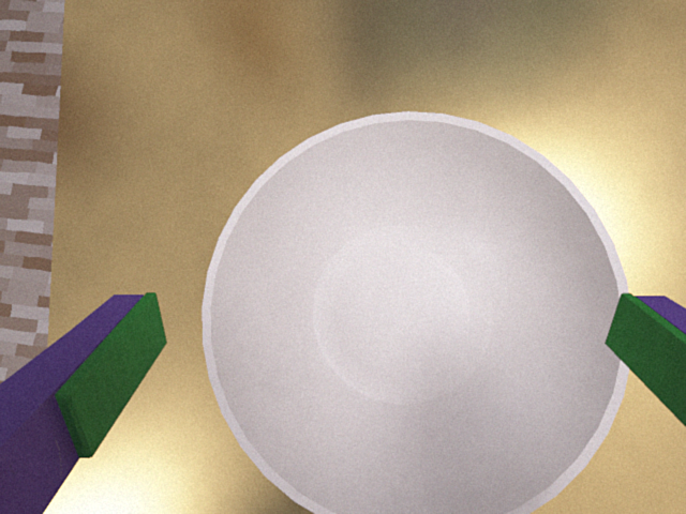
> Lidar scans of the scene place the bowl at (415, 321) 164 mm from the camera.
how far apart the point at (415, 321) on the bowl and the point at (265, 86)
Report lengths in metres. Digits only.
0.128
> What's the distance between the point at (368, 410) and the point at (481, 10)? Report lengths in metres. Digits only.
0.183
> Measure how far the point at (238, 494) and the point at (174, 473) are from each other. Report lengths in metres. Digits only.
0.029
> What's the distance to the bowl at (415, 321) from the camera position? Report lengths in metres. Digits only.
0.164
